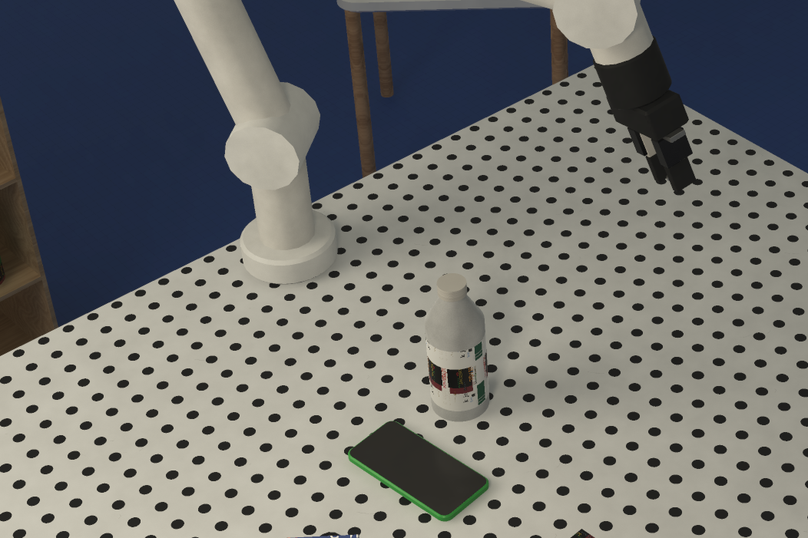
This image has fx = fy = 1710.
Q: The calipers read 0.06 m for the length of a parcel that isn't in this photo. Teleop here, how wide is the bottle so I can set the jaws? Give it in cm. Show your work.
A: Distance from the camera ≈ 173.8 cm
Endpoints: (427, 349), (485, 345)
Span in pixels = sqrt((485 - 427)^2 + (349 - 345)^2) = 58 px
Physical span = distance from the camera * span in pixels / focal length = 173.8 * 58 / 1710 = 5.9 cm
